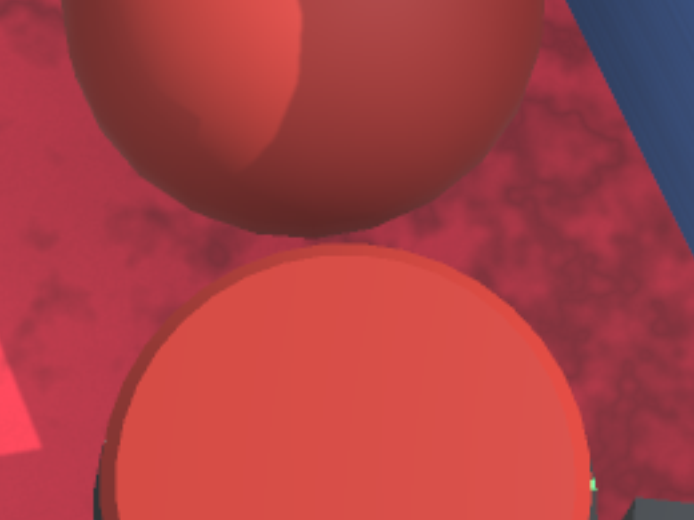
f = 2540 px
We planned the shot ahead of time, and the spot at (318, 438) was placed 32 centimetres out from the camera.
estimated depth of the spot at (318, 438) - 32 centimetres
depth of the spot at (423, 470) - 31.9 centimetres
